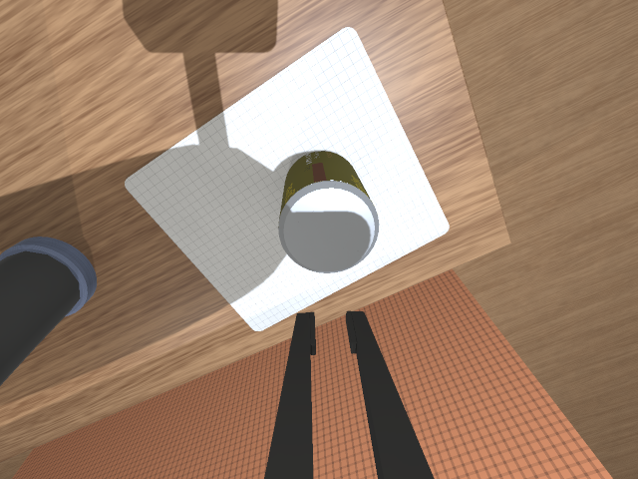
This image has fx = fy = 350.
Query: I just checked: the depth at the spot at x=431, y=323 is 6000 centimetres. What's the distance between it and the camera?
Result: 6000 centimetres can't be right. It looks like about 82.3 centimetres.
